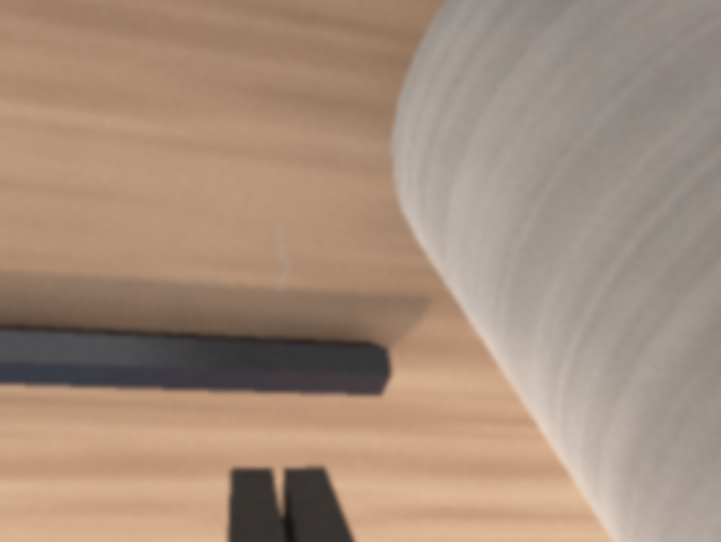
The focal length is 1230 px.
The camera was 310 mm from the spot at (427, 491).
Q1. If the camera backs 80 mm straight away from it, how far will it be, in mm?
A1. 390 mm.

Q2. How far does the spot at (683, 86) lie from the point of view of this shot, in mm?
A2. 177 mm.

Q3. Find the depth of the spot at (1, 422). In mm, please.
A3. 244 mm.

